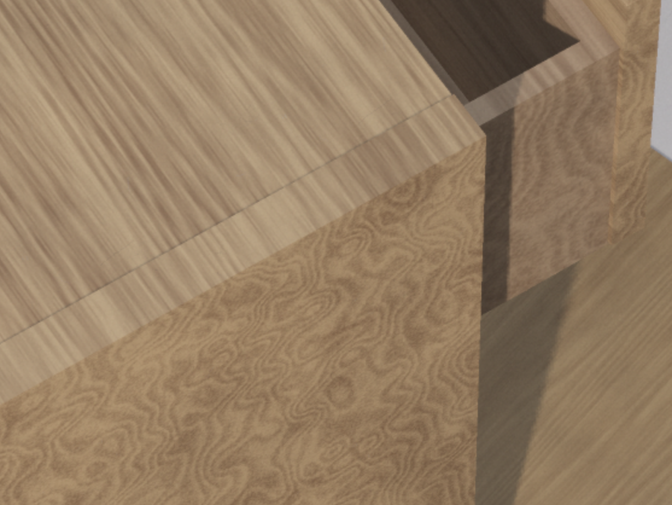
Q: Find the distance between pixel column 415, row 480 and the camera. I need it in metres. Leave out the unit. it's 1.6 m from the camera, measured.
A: 1.6
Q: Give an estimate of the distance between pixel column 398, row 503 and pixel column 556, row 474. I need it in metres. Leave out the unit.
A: 0.15
